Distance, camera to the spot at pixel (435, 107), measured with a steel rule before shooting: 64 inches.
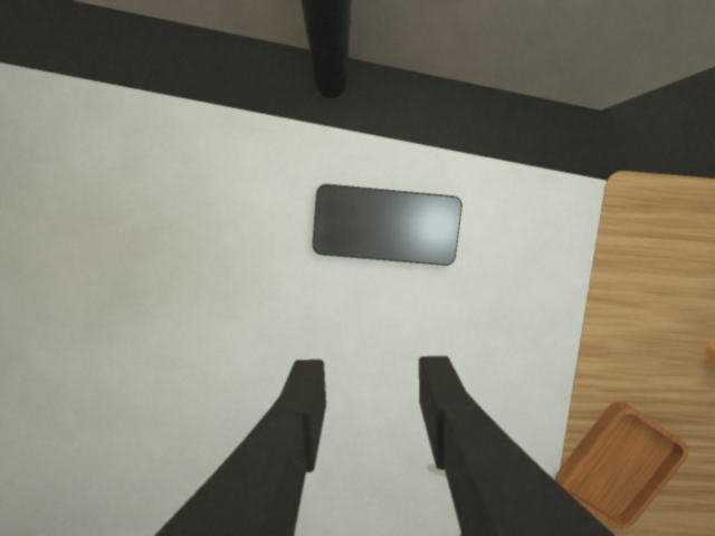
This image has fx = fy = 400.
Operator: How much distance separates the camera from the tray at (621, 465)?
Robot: 24.1 inches from the camera.
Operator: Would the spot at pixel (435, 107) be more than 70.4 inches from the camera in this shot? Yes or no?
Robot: No.
